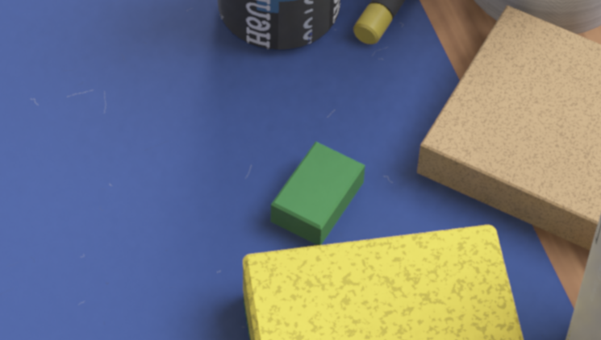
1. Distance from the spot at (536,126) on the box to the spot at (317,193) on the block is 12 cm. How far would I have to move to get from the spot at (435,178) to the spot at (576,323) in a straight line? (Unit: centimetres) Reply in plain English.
14 cm
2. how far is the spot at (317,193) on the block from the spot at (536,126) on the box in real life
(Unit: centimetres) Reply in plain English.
From what you told me, 12 cm.
